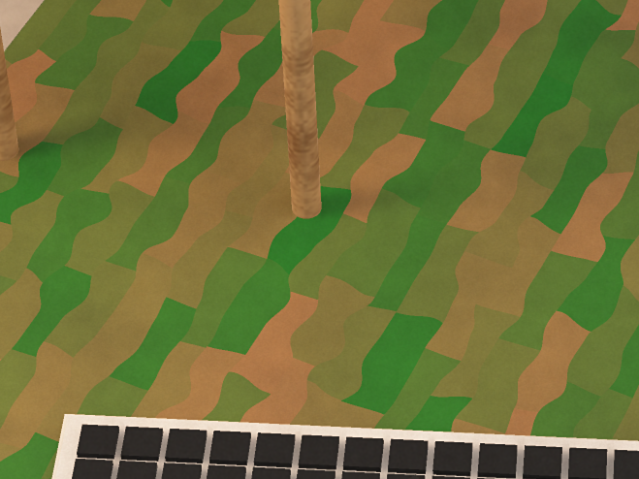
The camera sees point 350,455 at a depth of 1.3 m.
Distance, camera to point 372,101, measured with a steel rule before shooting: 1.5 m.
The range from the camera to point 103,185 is 1.47 m.
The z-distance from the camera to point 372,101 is 1.5 m.
